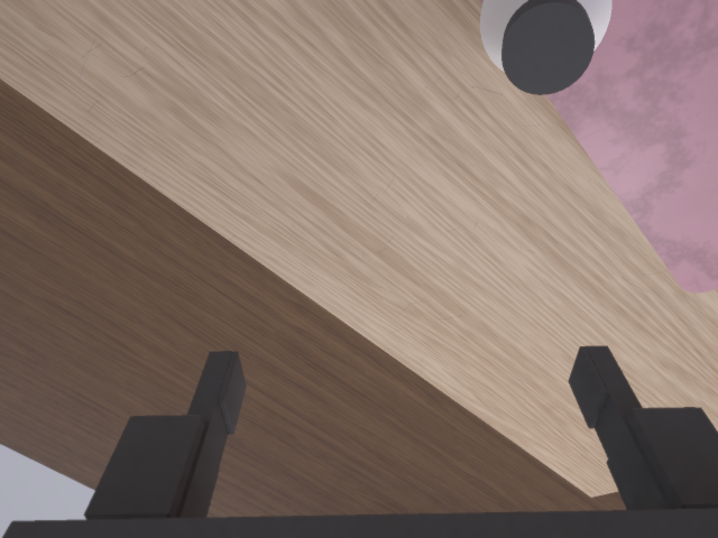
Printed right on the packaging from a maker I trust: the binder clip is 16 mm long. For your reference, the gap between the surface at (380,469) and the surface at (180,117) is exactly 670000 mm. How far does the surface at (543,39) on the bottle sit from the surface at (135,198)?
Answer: 1642 mm
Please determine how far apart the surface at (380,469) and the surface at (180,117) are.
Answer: 670000 mm can't be right. It looks like about 2318 mm.
